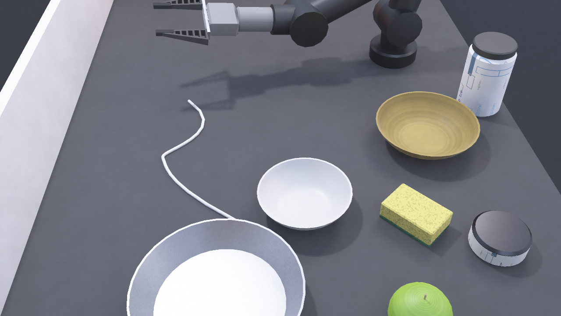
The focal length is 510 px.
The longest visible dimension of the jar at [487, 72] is 15.2cm.
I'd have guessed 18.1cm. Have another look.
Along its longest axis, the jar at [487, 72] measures 15.2cm.
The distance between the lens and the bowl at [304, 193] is 86.9cm.
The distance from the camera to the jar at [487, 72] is 93cm.
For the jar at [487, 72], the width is 8.1cm.
